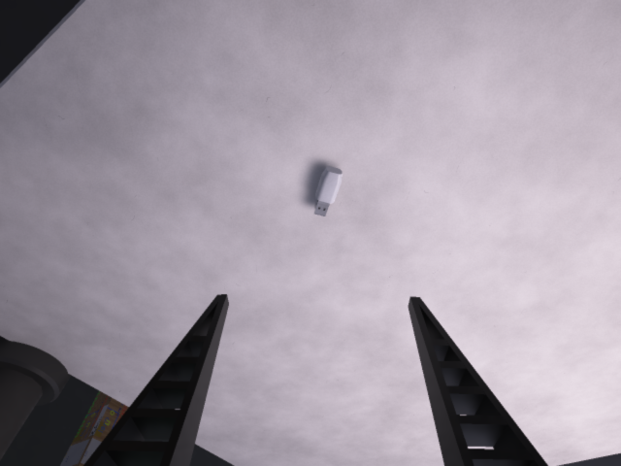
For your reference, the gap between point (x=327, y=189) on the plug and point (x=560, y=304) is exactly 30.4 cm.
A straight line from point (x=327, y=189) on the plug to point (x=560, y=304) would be 30.4 cm long.
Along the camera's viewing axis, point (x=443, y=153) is 29 cm out.
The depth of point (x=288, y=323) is 41.9 cm.
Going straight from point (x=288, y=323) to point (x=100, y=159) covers 25.8 cm.
